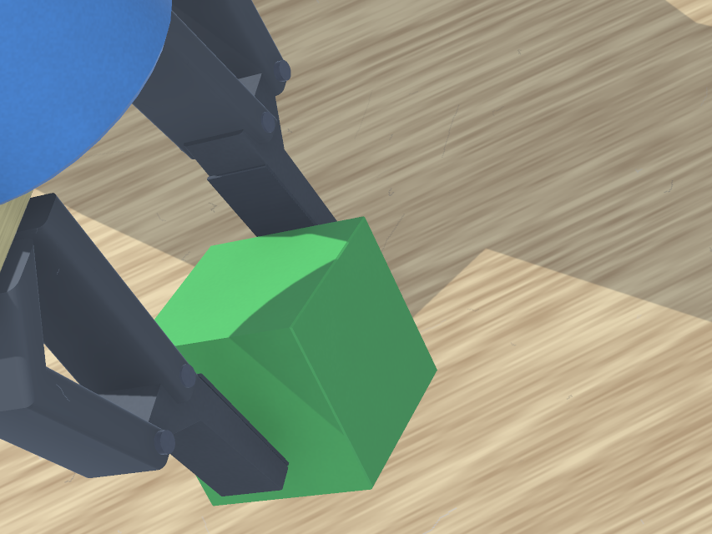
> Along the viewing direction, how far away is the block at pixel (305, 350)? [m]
About 0.37 m.
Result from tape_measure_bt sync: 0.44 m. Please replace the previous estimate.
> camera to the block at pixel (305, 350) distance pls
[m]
0.44 m.
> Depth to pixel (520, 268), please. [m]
About 0.61 m.
